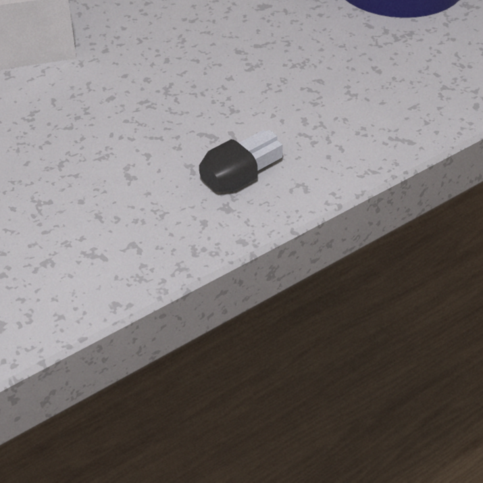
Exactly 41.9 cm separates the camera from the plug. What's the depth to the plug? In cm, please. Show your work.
Depth = 41.9 cm (given)
Answer: 41.9 cm
